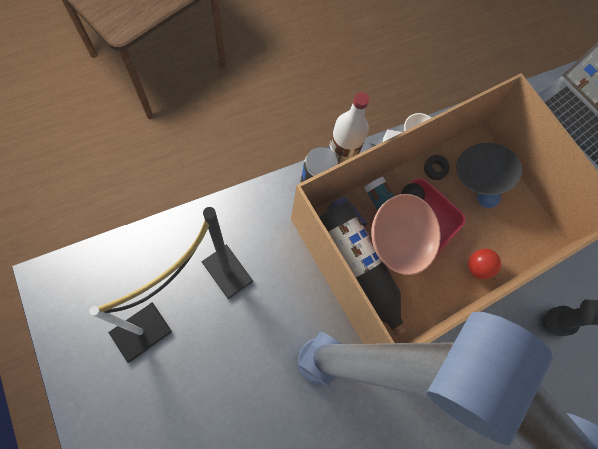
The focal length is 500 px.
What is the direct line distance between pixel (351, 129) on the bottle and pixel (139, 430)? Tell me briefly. My estimate is 0.789 m.
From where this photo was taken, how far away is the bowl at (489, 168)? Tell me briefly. About 1.255 m from the camera.
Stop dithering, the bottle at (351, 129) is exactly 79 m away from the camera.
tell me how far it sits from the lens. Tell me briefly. 79 m can't be right. It looks like about 1.078 m.
